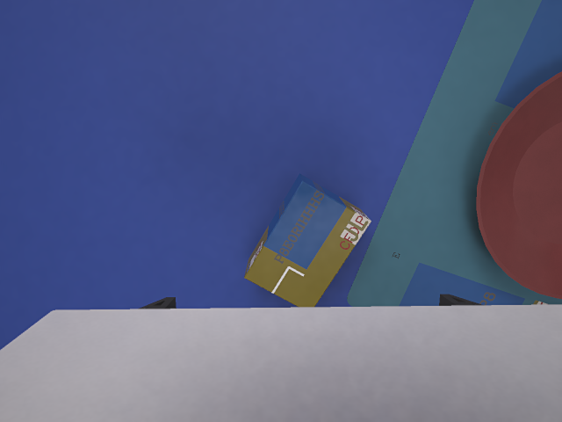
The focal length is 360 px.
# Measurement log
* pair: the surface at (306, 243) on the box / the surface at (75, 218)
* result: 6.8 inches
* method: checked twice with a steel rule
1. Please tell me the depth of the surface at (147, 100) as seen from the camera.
The depth is 9.9 inches.
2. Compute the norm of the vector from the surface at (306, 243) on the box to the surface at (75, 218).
Straight line: 6.8 inches.
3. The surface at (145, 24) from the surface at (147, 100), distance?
1.9 inches
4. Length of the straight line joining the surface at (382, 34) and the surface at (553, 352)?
I get 9.1 inches.
